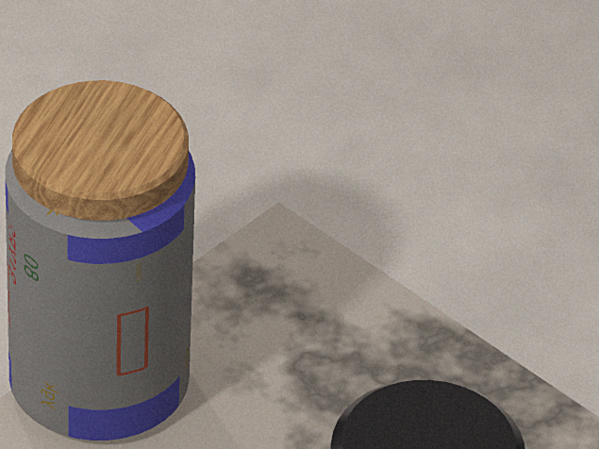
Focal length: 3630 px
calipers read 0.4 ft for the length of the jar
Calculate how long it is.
0.4 ft.
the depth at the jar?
3.7 ft.
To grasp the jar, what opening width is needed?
0.2 ft.
